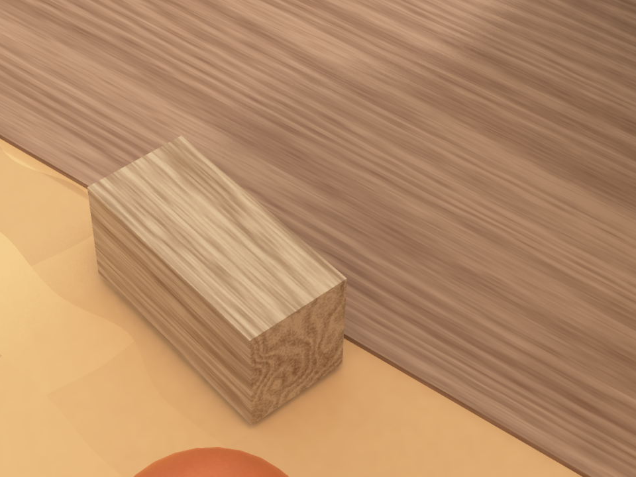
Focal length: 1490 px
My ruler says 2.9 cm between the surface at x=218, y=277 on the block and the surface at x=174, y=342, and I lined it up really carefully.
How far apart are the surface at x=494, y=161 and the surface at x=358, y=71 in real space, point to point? ~4.9 cm
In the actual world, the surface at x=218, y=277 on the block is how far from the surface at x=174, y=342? 2.9 cm
